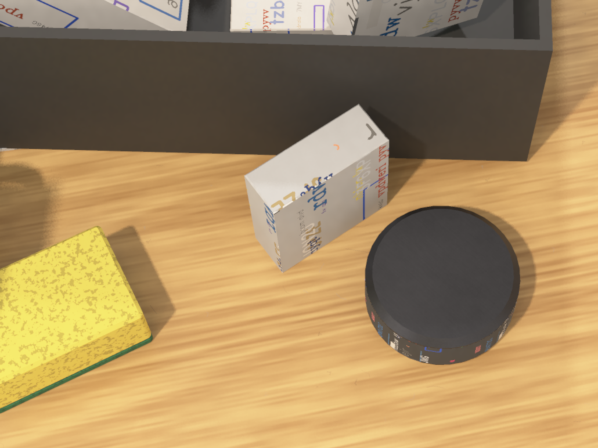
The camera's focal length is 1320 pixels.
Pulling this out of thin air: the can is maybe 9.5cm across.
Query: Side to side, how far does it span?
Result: approx. 8.4cm
